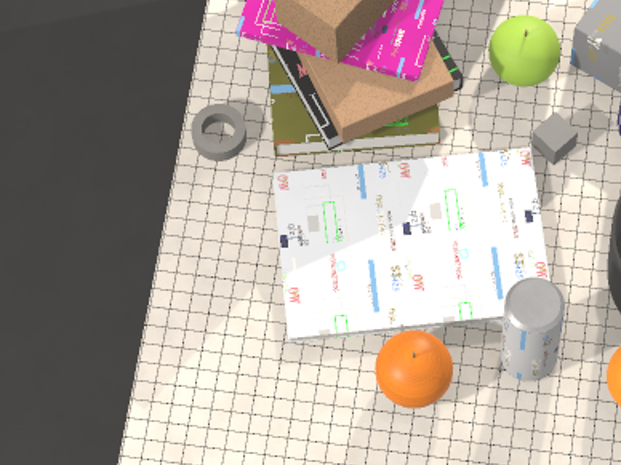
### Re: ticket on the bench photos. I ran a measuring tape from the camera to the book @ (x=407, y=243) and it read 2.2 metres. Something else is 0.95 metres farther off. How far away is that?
3.15 metres

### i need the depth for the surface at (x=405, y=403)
~2.11 metres

